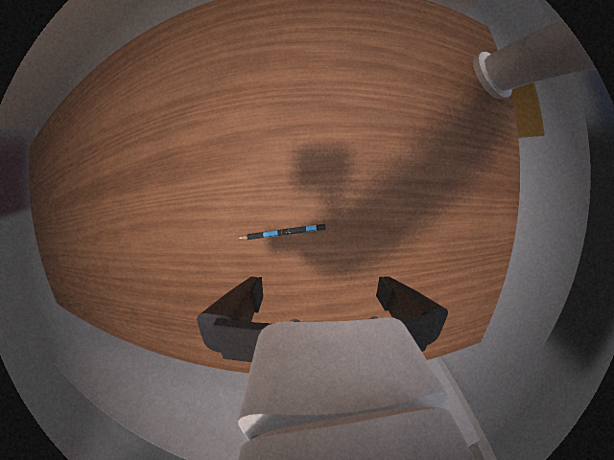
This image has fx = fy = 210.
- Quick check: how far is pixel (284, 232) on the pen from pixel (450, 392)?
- about 664 millimeters
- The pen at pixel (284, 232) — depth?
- about 255 millimeters
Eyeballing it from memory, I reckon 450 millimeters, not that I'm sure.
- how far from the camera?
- about 255 millimeters
